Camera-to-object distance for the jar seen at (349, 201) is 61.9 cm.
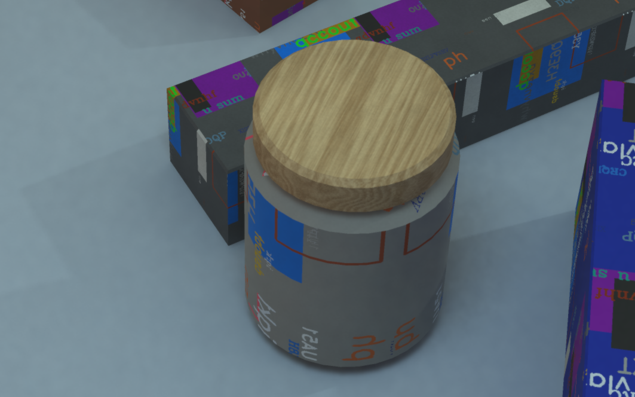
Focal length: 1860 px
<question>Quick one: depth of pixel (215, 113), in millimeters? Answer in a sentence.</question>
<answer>That's 715 mm.</answer>
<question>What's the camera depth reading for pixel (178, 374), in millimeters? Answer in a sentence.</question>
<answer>That's 689 mm.</answer>
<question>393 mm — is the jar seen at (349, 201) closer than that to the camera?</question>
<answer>Nope</answer>
